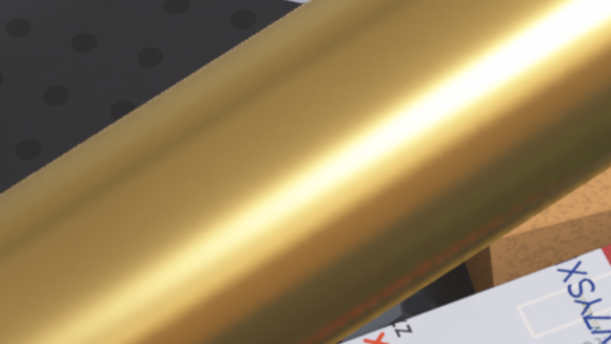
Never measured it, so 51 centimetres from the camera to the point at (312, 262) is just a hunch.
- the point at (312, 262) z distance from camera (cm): 69.5
